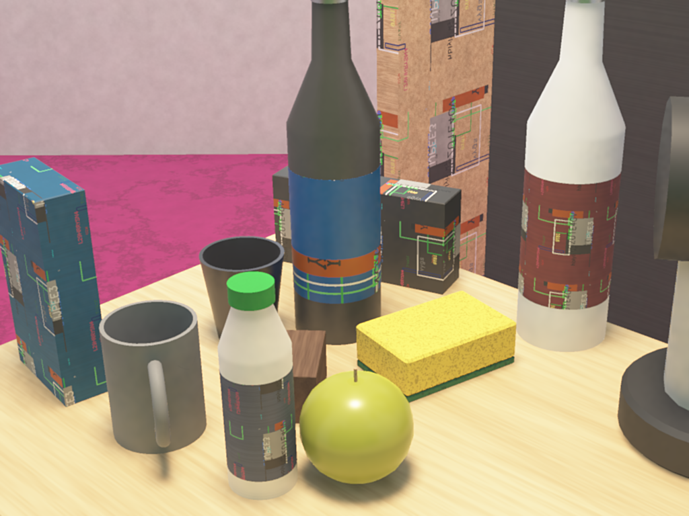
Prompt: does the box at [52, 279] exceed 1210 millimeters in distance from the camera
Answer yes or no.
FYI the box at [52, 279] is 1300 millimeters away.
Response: yes

